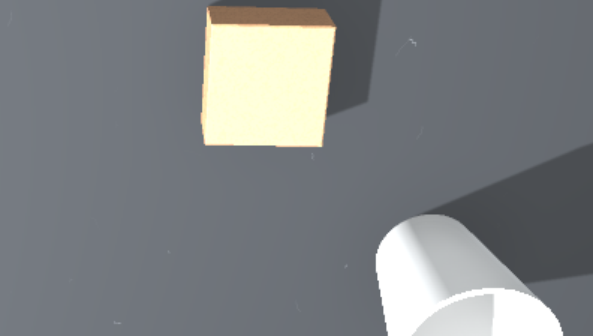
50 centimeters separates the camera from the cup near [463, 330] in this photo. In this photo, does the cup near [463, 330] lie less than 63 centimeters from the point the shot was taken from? yes
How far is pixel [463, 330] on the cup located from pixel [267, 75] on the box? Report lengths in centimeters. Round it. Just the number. 19
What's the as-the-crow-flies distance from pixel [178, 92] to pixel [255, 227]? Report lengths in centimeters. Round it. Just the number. 9
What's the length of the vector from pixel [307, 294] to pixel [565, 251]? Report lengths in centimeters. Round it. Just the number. 15
